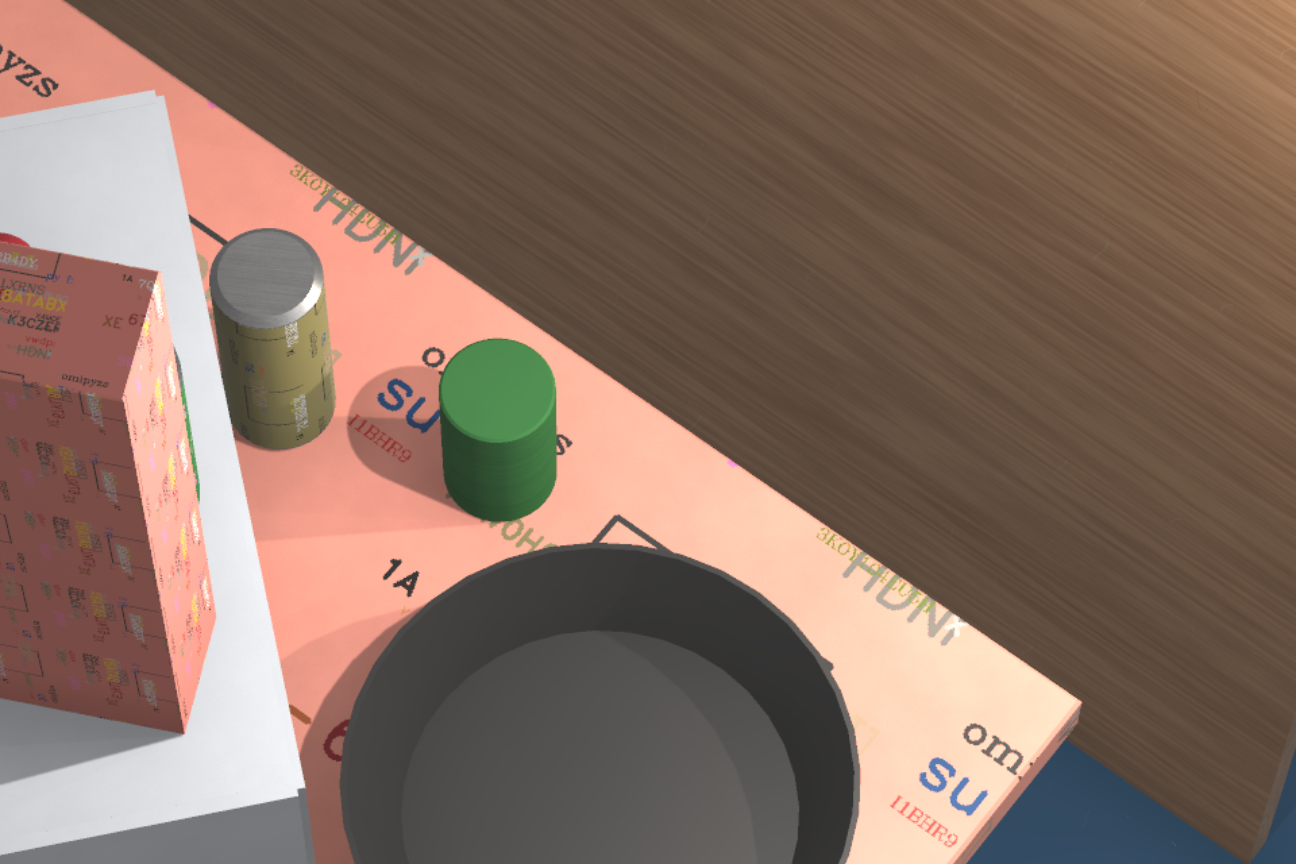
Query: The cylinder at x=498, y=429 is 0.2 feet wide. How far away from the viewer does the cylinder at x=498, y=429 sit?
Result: 8.9 feet
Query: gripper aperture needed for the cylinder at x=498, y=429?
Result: 0.2 feet
